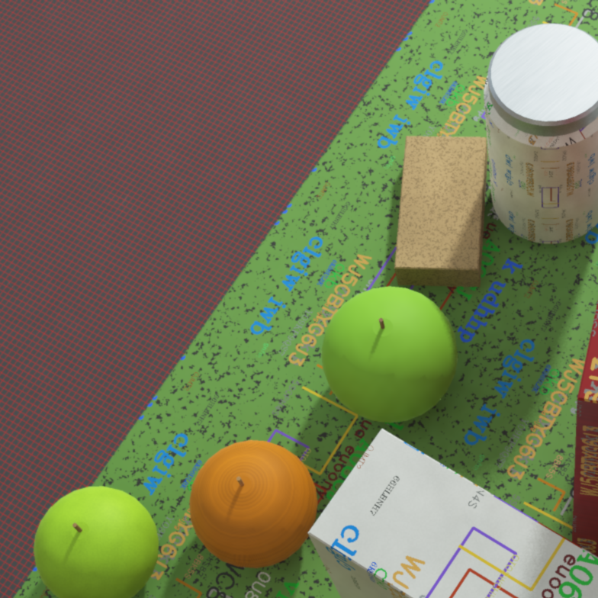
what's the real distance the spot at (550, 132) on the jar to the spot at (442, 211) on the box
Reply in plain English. A straight line from the spot at (550, 132) on the jar to the spot at (442, 211) on the box would be 13 centimeters long.
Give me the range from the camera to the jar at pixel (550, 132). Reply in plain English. The camera is separated from the jar at pixel (550, 132) by 82.8 centimeters.
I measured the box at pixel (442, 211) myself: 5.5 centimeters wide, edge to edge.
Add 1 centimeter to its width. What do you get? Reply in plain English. It works out to 6.5 centimeters.
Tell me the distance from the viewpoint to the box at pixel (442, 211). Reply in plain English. The z-distance from the camera to the box at pixel (442, 211) is 92.9 centimeters.
